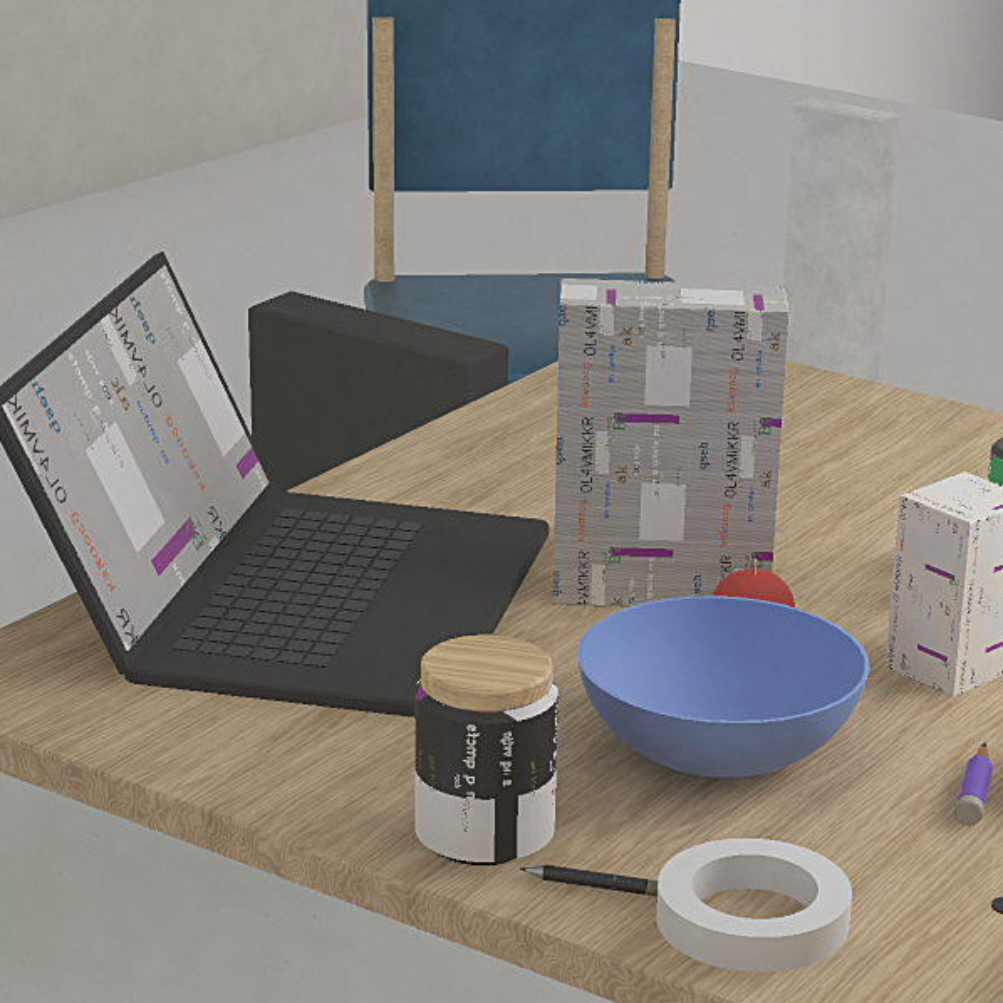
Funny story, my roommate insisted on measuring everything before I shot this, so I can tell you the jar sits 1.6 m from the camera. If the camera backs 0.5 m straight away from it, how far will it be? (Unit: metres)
That would be 2.1 m.
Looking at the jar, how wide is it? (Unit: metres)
0.08 m wide.
